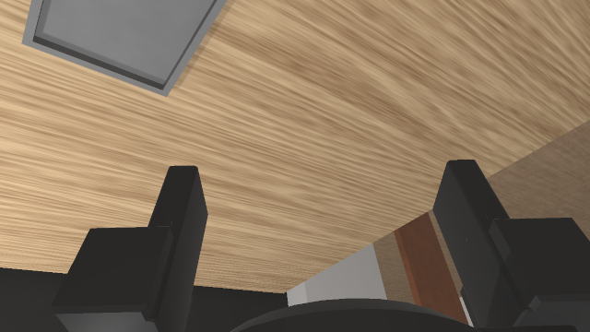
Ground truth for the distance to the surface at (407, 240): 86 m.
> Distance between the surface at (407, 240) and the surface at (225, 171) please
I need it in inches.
73.1 inches
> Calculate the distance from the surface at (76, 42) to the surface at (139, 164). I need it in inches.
7.5 inches
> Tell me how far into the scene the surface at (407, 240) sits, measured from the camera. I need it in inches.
That 86 m doesn't fit this picture. I'd estimate 86.5 inches.
